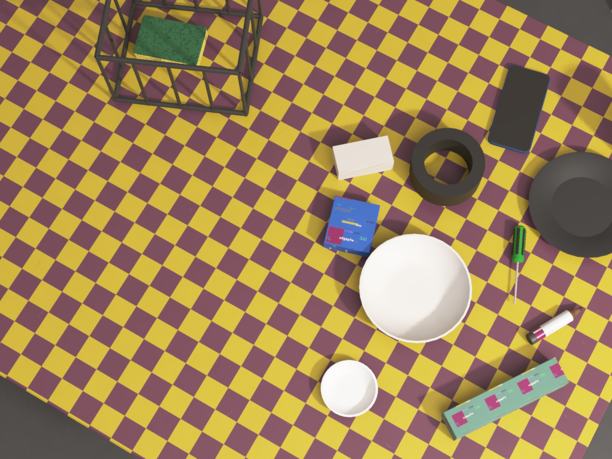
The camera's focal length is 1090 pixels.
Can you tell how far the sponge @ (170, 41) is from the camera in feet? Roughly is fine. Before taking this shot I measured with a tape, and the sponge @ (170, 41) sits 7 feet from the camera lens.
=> It's 7 feet away.
